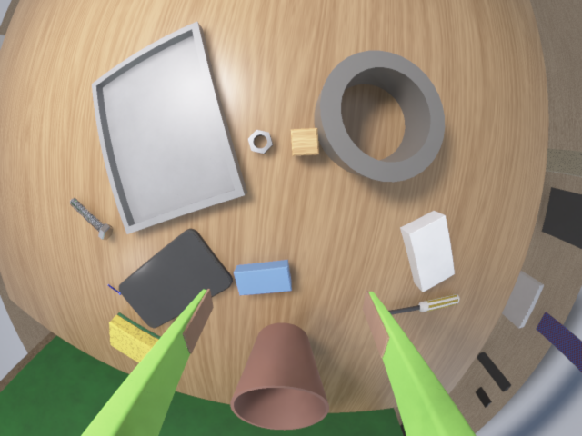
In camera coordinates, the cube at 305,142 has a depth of 0.19 m.
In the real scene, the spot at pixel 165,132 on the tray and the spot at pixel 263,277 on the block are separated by 0.17 m, point to point.
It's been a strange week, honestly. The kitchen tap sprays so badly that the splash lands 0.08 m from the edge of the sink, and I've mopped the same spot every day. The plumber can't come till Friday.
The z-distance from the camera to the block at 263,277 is 0.22 m.
